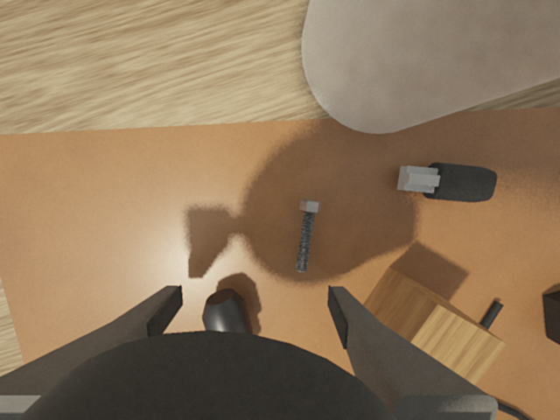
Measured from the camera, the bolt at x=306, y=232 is 113 mm away.
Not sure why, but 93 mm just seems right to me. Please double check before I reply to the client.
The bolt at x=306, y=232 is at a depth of 113 mm.
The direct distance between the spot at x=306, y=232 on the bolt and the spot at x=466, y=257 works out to 93 mm.
